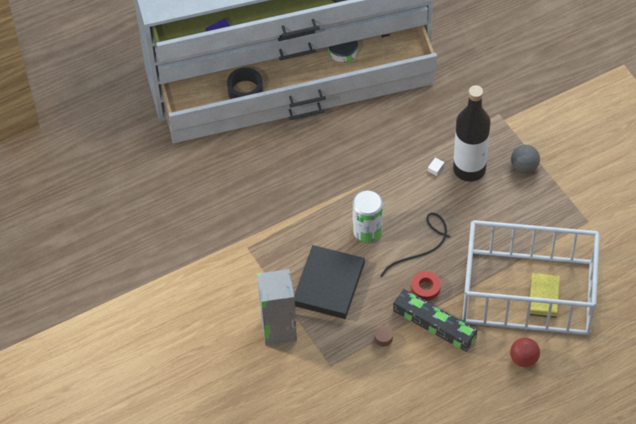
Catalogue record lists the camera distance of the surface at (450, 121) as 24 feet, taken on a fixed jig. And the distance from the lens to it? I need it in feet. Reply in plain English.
Seen from the camera, the surface at (450, 121) lies at a depth of 24 feet.

